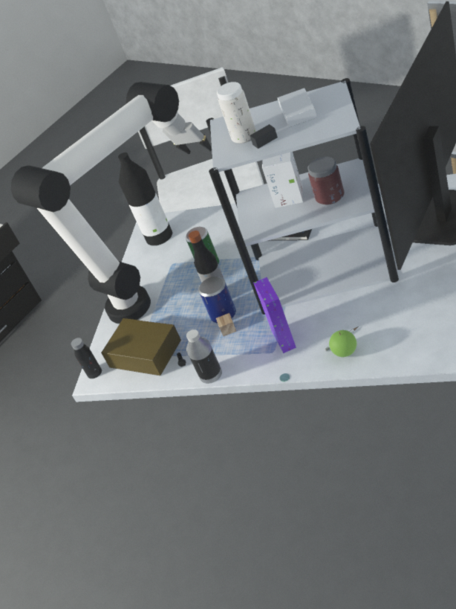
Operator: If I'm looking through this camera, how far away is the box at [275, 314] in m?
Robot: about 2.05 metres
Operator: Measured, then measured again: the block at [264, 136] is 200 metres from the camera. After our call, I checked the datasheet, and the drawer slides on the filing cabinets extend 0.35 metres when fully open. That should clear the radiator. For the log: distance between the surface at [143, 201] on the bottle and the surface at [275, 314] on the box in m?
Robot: about 0.66 metres
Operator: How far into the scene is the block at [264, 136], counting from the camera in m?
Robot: I think there's been a mix-up: it looks like 1.95 metres, not 200 metres.
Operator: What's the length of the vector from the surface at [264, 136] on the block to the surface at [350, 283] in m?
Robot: about 0.49 metres
